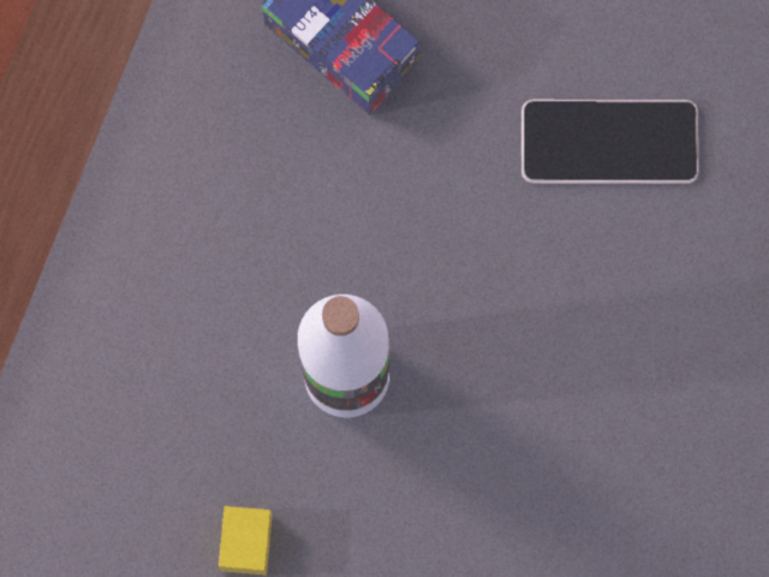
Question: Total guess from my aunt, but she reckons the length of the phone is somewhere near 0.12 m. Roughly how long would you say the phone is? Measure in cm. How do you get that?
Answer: Distance from the camera ~ 297.3 cm
Edges: (522, 141), (697, 141)
Span in the image = 697 - 522 = 175 px
Focal length ~ 3300 px
Real span = distance from the camera * span in the image / focal length = 297.3 * 175 / 3300 = 15.8 cm
